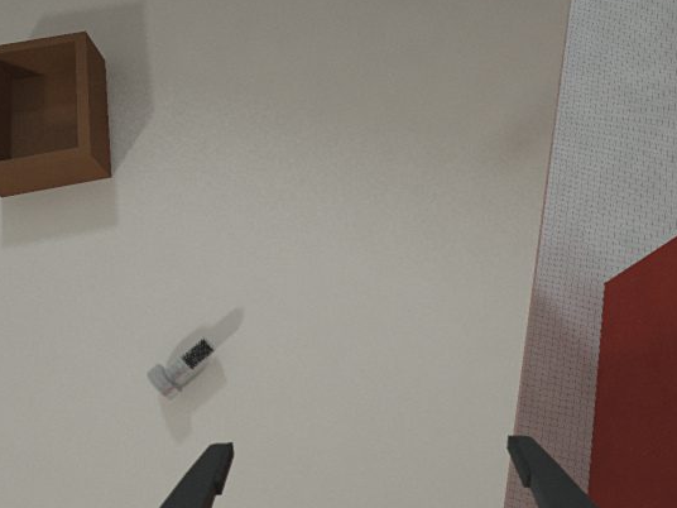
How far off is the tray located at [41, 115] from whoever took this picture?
The camera is 13 inches from the tray located at [41, 115].
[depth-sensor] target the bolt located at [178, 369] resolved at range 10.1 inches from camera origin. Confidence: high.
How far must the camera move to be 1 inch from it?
It works out to 9.1 inches.
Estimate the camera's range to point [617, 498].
That's 30.1 inches.
